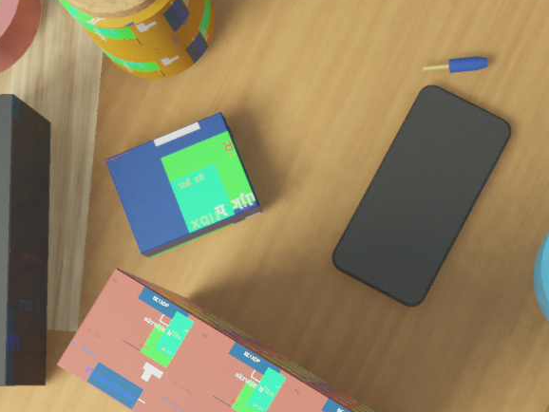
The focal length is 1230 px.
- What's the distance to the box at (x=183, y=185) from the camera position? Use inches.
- ~32.4 inches
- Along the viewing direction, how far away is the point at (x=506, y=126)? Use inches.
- ~32.6 inches
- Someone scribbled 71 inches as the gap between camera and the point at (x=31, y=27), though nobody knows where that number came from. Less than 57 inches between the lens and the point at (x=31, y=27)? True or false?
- true
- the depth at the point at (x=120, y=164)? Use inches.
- ~32.7 inches
